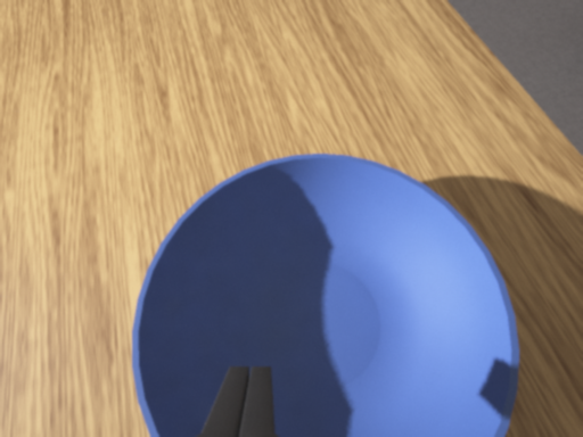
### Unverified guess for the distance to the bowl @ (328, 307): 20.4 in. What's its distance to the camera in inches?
7.7 in

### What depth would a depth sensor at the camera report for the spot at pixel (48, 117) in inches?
11.2 in

